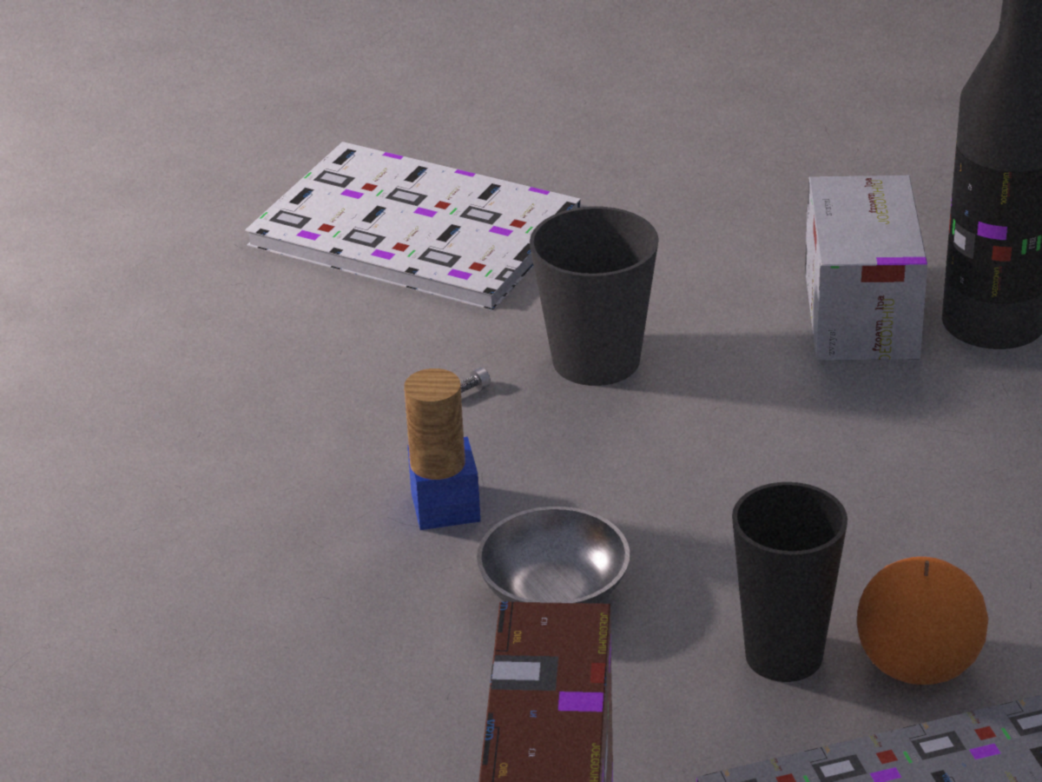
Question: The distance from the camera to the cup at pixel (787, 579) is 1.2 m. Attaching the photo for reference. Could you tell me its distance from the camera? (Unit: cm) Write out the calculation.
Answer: Depth ≈ 120.0 cm (your figure)
No estimate is needed, so the answer is 120.0 cm.
